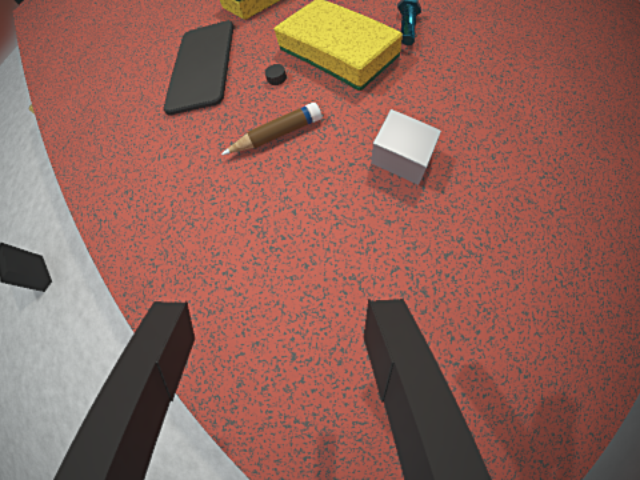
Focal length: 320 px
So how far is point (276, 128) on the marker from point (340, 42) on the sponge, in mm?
107
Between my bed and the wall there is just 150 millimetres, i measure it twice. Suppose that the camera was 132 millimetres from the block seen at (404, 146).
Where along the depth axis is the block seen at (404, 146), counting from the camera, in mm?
132
